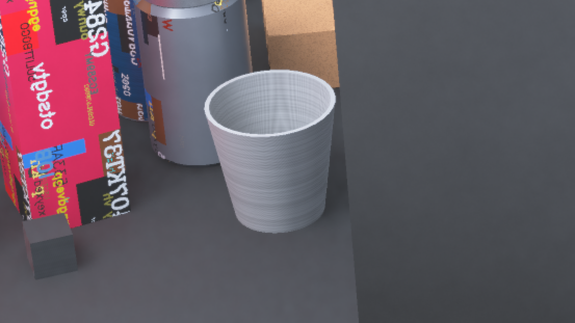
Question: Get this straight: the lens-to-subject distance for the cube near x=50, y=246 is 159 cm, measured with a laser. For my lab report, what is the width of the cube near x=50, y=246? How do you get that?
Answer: Distance from the camera ≈ 159.0 cm (given)
Edge pixels: (27, 251), (73, 241)
Size in the image = sqrt((73 - 27)^2 + (251 - 241)^2) = 47 px
Focal length ≈ 2550 px
Actual size = distance from the camera * size in the image / focal length = 159.0 * 47 / 2550 = 2.9 cm
